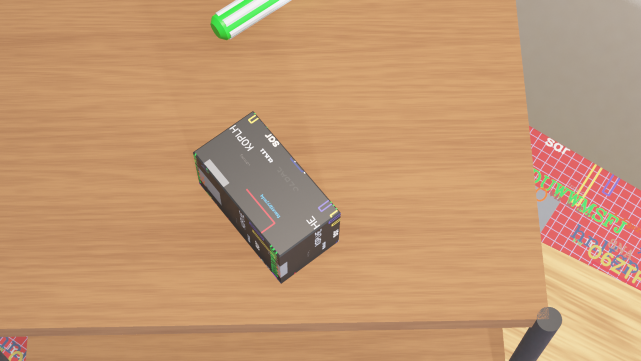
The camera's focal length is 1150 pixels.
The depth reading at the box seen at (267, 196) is 60.3 cm.
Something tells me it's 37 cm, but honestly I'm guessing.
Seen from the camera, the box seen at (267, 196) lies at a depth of 60.3 cm.
